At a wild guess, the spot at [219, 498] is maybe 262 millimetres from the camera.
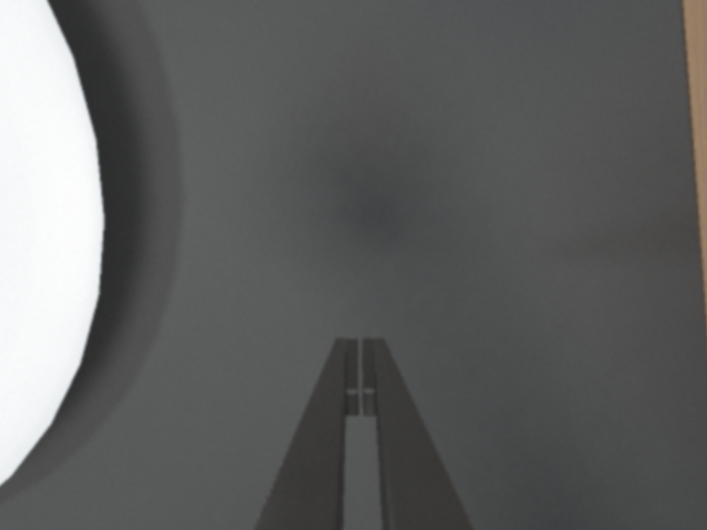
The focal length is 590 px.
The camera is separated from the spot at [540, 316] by 178 millimetres.
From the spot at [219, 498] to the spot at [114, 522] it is 36 millimetres.
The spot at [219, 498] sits 196 millimetres from the camera.
